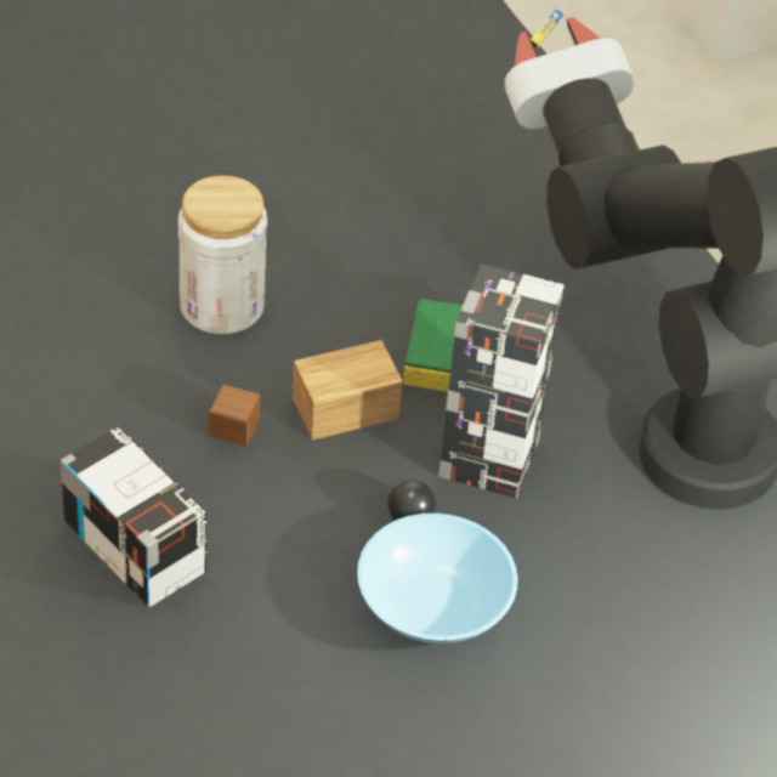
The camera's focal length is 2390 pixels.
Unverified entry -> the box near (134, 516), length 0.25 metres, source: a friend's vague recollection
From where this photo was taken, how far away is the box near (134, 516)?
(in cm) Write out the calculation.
Real size ≈ 15.1 cm
Edges: (73, 453), (195, 577)
Size in pixels = √((195 − 73)² + (577 − 453)²) = 174 px
Depth = focal length × real size / size in pixels = 2390 × 15.1 / 174 = 207.4 cm
